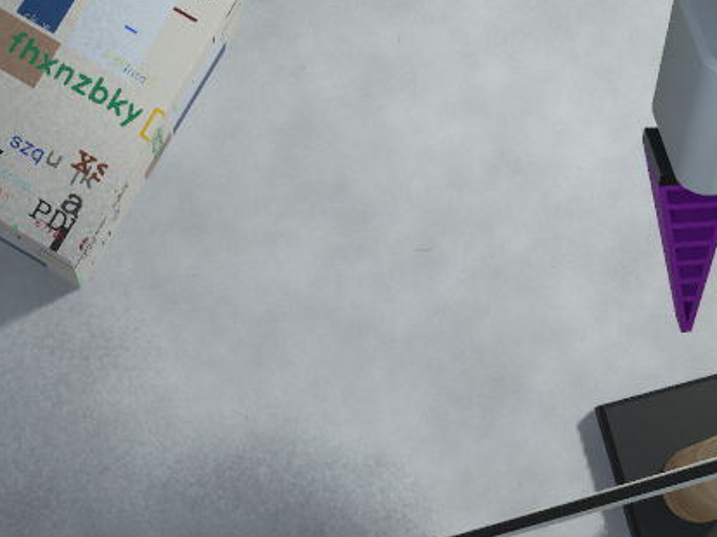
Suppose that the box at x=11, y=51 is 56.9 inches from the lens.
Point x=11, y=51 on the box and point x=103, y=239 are 4.7 inches apart.
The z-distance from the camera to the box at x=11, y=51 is 56.9 inches.
